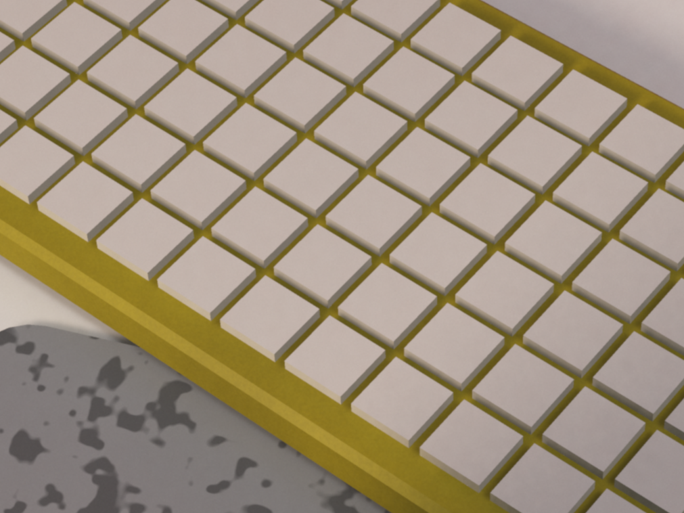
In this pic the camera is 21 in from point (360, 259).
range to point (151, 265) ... 21 in
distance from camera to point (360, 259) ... 21 in
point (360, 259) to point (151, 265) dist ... 2 in
